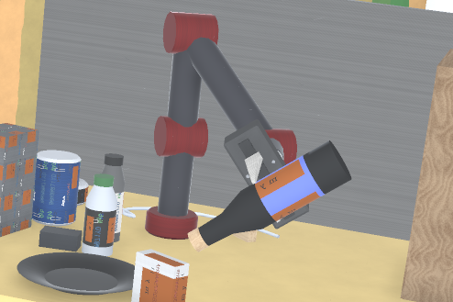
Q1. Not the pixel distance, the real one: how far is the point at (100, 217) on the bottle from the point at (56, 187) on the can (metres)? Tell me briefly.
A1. About 0.16 m apart.

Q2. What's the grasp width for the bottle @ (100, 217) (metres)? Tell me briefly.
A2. Close to 0.05 m.

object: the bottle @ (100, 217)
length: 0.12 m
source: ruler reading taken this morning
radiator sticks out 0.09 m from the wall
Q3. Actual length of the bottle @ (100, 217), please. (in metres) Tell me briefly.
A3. You said it's 0.12 m.

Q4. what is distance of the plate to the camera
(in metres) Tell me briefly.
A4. The camera is 1.9 m from the plate.

